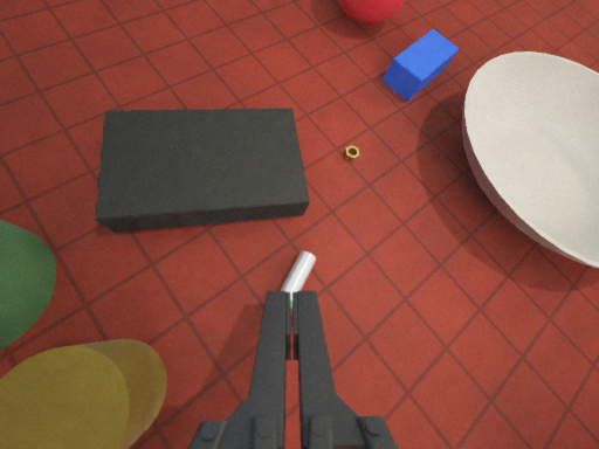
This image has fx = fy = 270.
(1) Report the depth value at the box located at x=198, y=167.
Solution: 15.2 cm
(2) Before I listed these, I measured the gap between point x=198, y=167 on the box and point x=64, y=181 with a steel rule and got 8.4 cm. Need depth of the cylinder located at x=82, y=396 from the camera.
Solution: 9.4 cm
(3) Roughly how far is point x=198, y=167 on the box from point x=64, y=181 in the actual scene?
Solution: 8.4 cm
